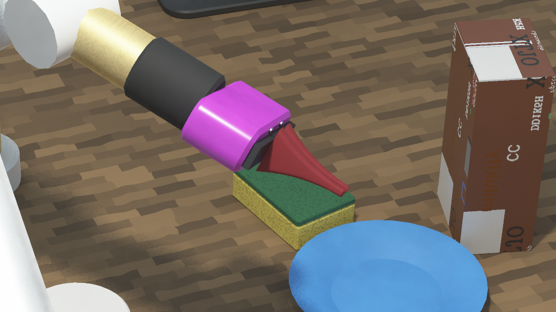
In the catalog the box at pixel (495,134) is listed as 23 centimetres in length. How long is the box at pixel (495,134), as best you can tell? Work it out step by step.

Physical size = 23.0 cm (from the question)
There's nothing to calculate: the length is 23.0 cm.
